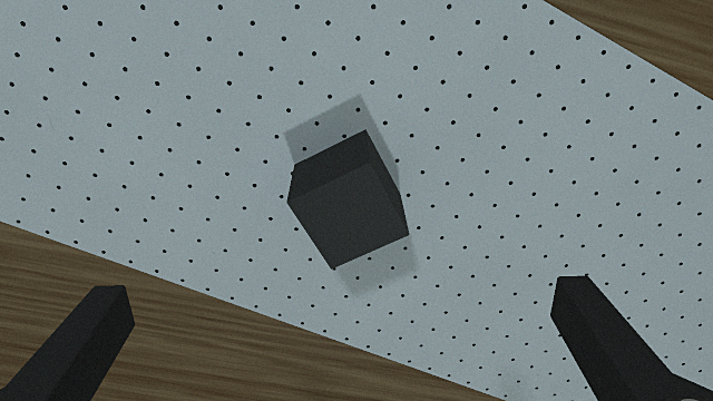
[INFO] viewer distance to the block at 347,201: 0.203 m.
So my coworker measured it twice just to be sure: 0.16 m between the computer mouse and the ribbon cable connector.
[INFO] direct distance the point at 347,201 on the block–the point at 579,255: 0.14 m.
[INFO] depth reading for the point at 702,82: 0.224 m.
